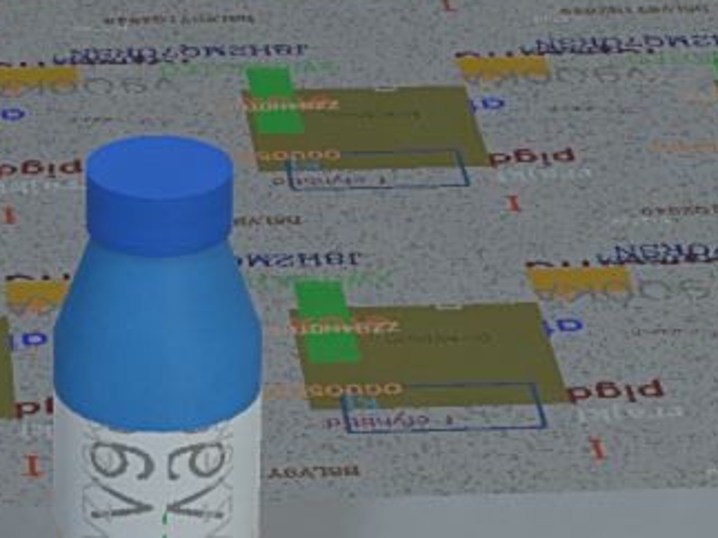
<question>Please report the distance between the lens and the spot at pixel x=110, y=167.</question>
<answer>Approx. 82.9 centimeters.</answer>
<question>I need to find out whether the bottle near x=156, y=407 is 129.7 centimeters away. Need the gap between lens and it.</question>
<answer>Approx. 83.1 centimeters.</answer>
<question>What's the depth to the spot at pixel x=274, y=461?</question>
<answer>Approx. 253 centimeters.</answer>
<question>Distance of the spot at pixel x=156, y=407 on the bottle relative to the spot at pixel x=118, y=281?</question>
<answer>Approx. 2.7 centimeters.</answer>
